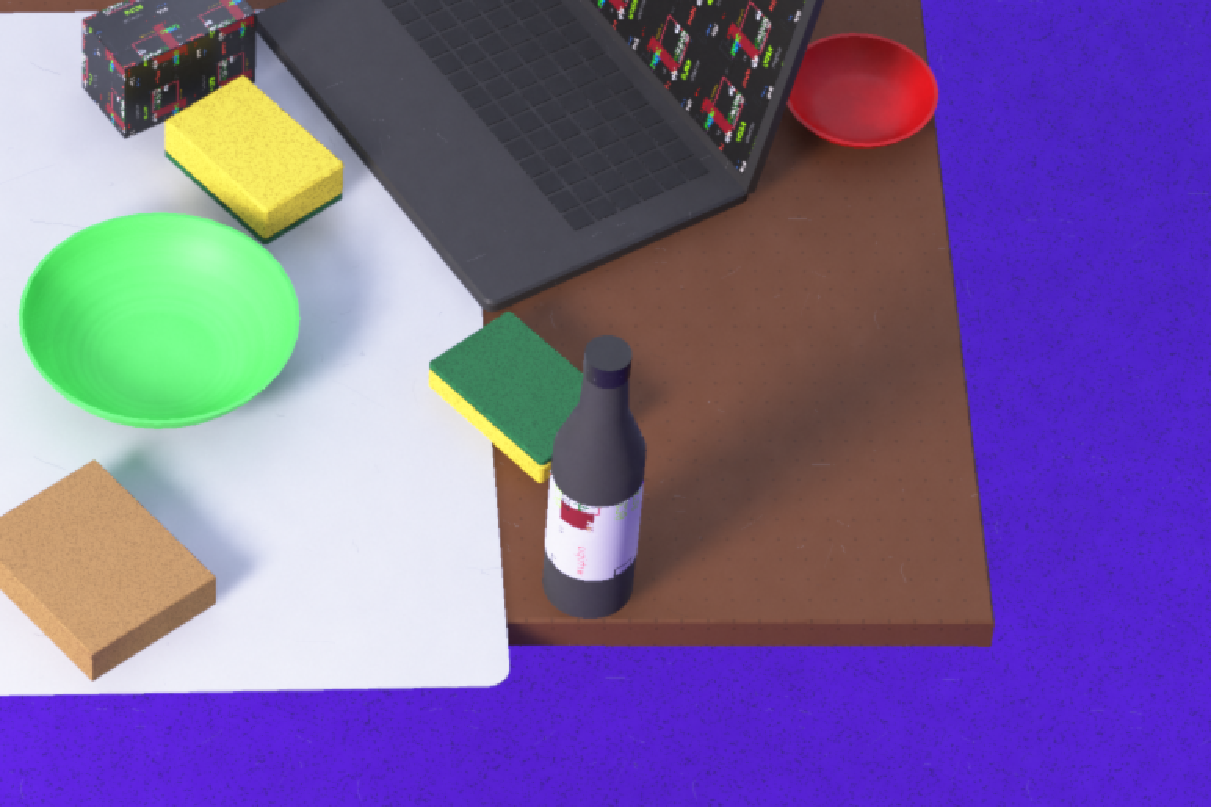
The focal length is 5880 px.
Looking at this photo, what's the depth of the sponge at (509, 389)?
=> roughly 3.95 metres
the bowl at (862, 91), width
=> roughly 0.1 metres
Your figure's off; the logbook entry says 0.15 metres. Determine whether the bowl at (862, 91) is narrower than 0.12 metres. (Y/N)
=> N
